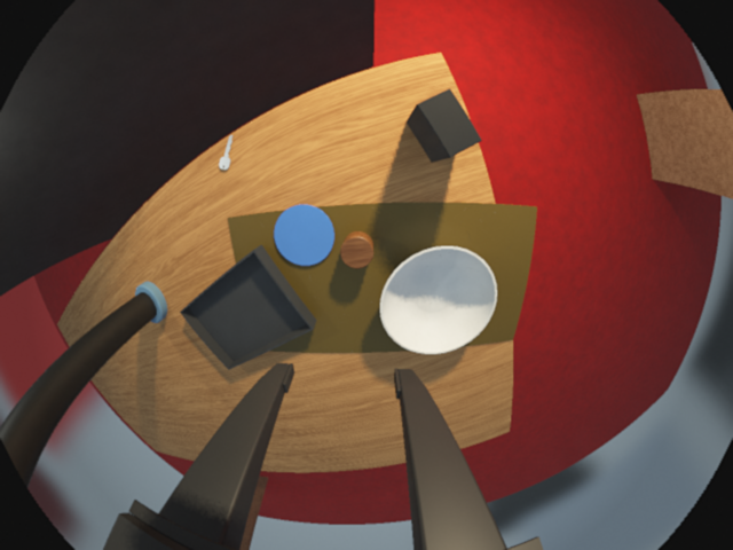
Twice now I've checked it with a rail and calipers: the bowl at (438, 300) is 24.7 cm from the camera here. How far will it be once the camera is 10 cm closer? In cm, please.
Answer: 14.7 cm
